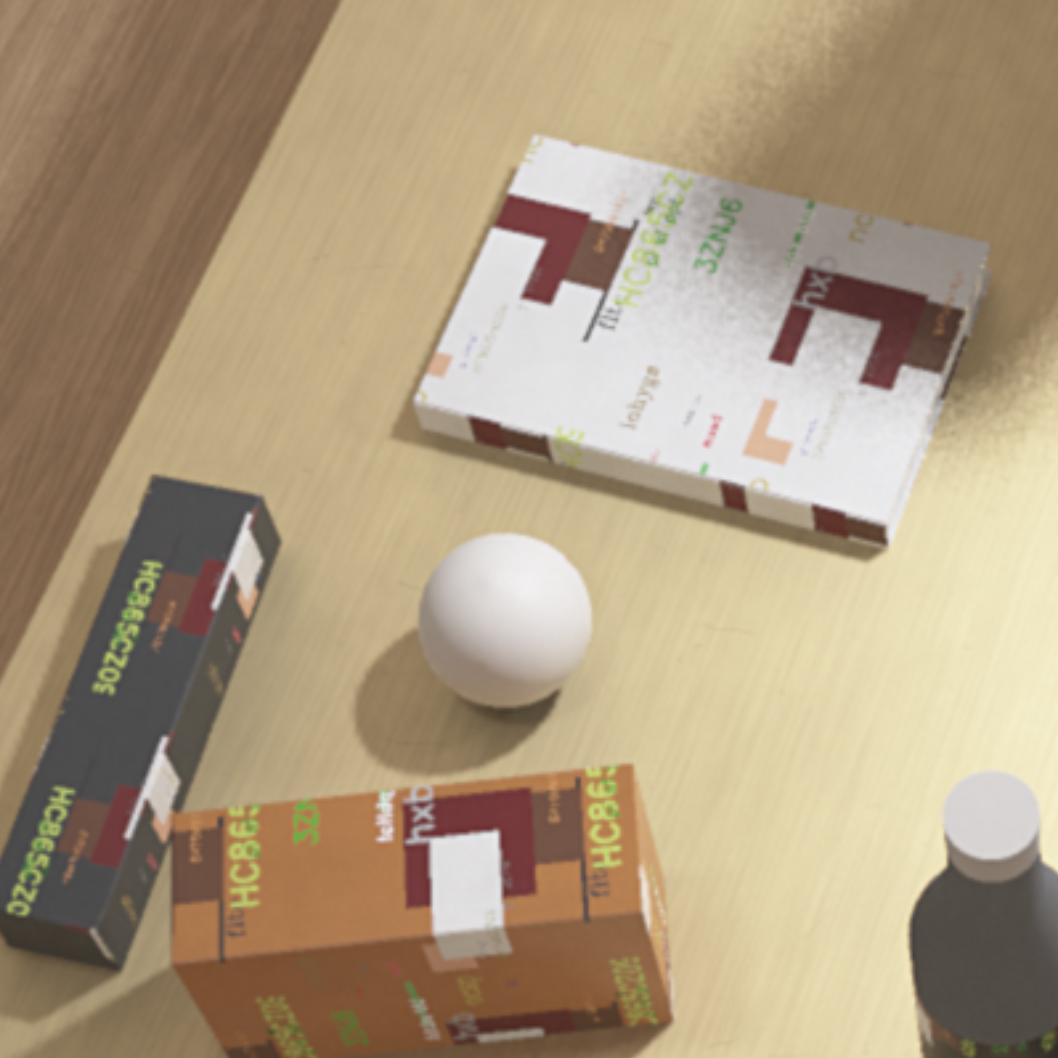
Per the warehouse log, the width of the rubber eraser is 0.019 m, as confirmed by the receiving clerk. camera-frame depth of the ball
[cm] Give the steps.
Actual size ~ 6.4 cm
Edge pixels: (444, 560), (564, 680)
Size in the image = sqrt((564 - 444)**2 + (680 - 560)**2) = 170 px
Focal length ~ 3410 px
Distance from the camera = focal length * actual size / size in the image = 3410 * 6.4 / 170 = 128.4 cm
